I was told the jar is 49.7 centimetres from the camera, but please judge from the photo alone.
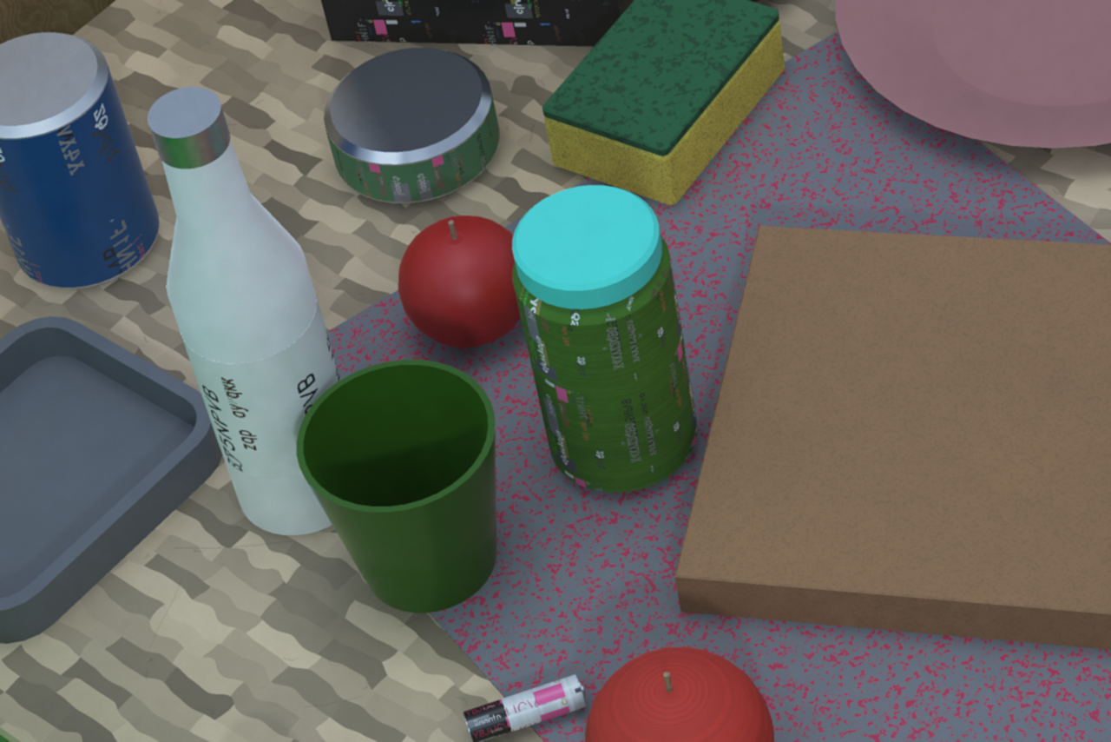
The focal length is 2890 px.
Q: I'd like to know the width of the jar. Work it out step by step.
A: Distance from the camera ≈ 123.8 cm
Edge pixels: (528, 355), (679, 322)
Size in pixels = √((679 − 528)² + (355 − 322)²) = 155 px
True size = distance from the camera × size in pixels / focal length = 123.8 × 155 / 2890 = 6.6 cm
